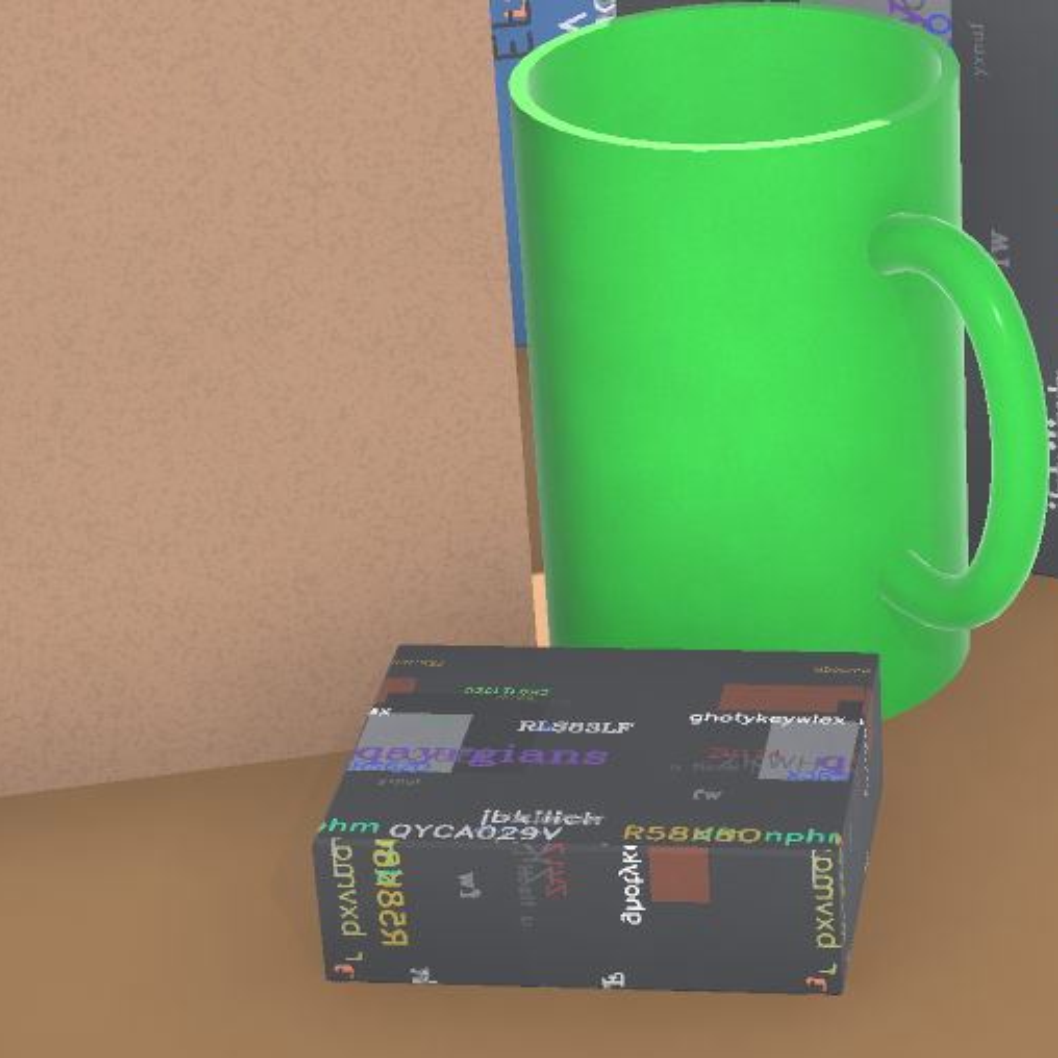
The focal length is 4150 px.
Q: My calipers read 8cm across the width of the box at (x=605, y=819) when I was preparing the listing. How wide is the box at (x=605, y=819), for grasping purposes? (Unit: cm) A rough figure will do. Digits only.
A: 8
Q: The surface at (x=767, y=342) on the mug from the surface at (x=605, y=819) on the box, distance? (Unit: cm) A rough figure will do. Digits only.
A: 8
